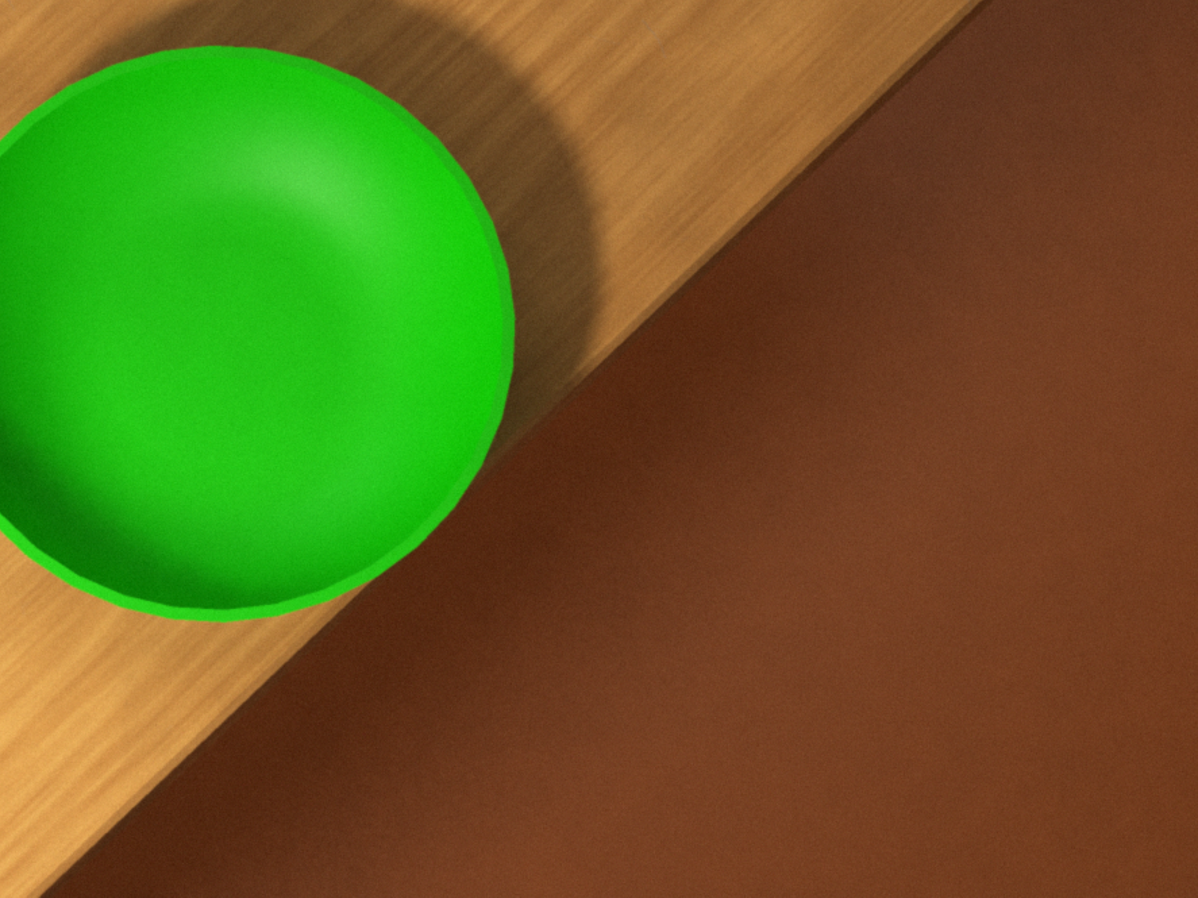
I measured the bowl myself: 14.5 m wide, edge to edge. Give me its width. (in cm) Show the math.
14.5 m can't be right, so I'll go by the picture.
Depth ~ 65.9 cm
Opposite edges: (11, 540), (425, 127)
Size in pixels = sqrt((425 - 11)**2 + (540 - 127)**2) = 585 px
Focal length ~ 2680 px
Physical size = depth * size in pixels / focal length = 65.9 * 585 / 2680 = 14.4 cm
